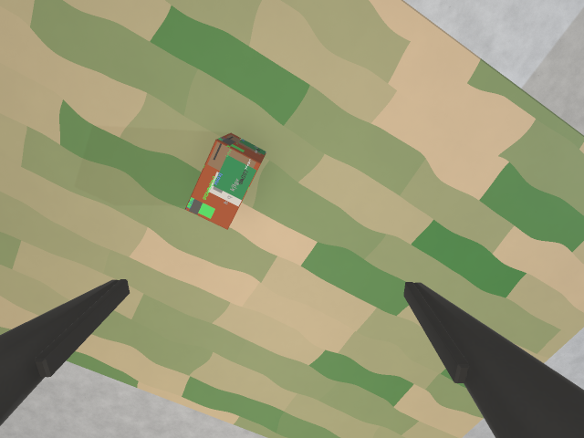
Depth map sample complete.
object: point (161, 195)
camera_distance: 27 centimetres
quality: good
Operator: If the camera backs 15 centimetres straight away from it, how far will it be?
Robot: 42 centimetres
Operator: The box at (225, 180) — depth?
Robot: 20.7 centimetres
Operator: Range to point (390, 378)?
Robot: 34.7 centimetres
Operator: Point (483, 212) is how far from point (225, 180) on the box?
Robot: 23.3 centimetres
